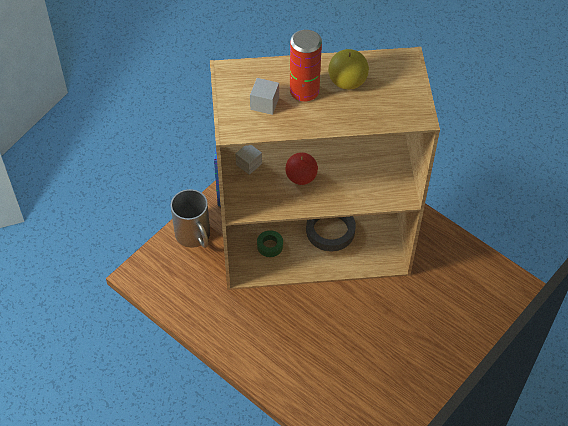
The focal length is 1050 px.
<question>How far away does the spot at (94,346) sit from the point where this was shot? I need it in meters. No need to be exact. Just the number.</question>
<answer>3</answer>
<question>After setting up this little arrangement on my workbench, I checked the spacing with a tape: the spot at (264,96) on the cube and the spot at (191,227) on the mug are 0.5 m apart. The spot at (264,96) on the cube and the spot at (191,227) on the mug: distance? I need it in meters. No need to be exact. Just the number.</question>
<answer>0.5</answer>
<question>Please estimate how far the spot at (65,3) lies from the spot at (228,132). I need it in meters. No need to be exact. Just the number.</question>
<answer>2.3</answer>
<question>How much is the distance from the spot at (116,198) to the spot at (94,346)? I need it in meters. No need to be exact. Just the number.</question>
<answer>0.5</answer>
